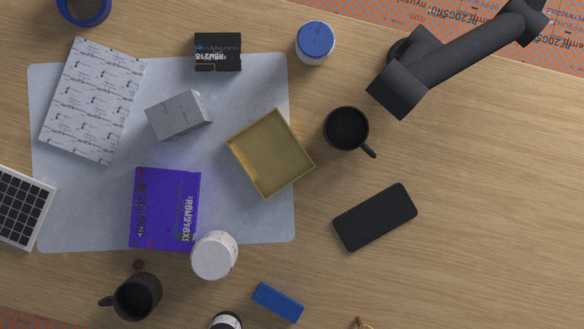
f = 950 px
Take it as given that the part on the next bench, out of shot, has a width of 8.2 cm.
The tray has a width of 12 cm.
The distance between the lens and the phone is 179 cm.
